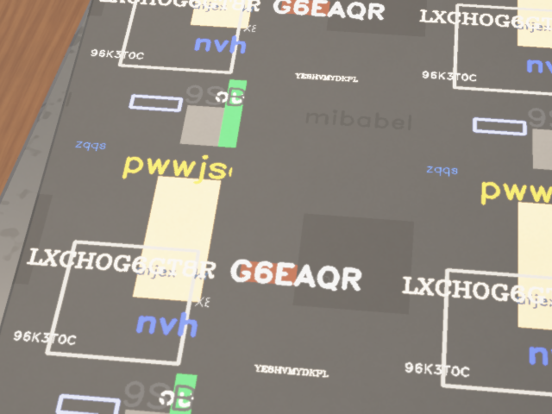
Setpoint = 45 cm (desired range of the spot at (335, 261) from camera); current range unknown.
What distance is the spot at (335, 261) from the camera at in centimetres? 27.6 cm
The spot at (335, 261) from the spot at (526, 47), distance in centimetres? 7.9 cm
